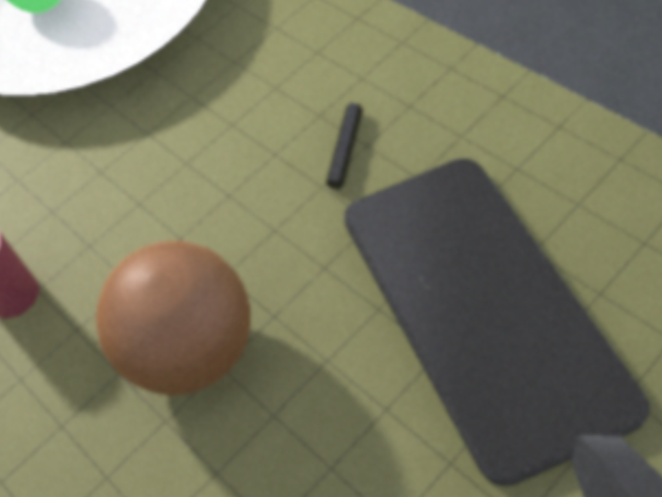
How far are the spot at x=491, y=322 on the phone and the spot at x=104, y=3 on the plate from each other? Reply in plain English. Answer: Close to 12.8 in.
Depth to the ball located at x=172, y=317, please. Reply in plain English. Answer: I'd say 12.8 in.
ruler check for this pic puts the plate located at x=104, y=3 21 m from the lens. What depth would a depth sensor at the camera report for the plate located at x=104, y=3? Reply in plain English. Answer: I think there's been a mix-up: it looks like 20.6 in, not 21 m.
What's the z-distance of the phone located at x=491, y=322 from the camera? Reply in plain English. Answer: The camera is 14.6 in from the phone located at x=491, y=322.
